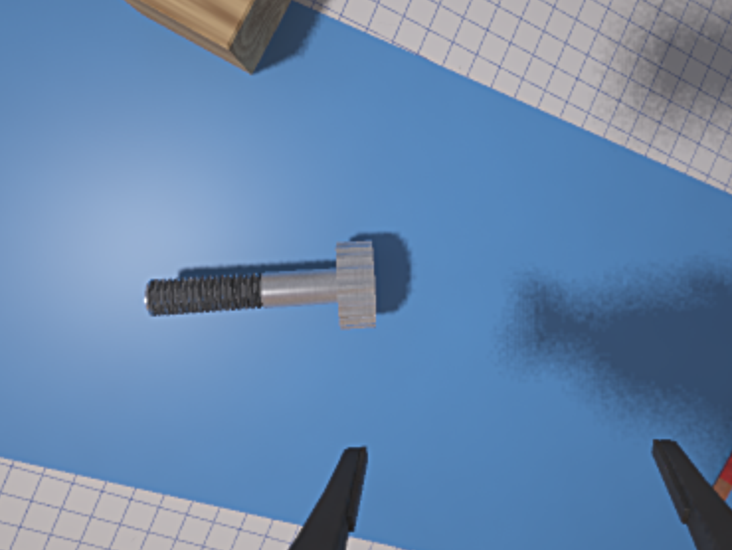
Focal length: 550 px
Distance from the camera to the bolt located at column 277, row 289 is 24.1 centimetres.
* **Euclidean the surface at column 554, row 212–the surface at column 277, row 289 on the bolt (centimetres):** 13.7
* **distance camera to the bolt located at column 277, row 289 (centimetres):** 24.1
